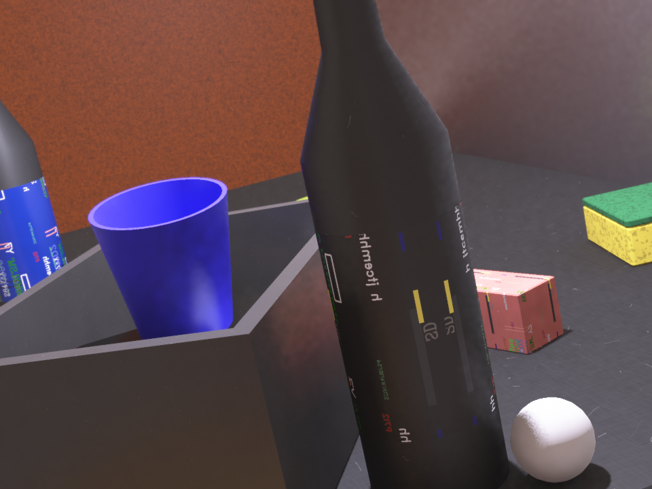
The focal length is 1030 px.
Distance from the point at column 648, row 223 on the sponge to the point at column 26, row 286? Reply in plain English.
Straight line: 586 mm.
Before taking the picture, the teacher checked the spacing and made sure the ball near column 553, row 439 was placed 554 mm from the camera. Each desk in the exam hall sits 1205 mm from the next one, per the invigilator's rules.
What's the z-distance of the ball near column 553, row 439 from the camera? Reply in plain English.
Based on your figure, 554 mm.
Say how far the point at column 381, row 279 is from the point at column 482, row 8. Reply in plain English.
1000 mm
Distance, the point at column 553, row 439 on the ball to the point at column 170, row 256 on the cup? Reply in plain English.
Straight line: 266 mm.
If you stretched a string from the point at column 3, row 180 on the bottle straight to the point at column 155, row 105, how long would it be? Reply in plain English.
I get 2953 mm.
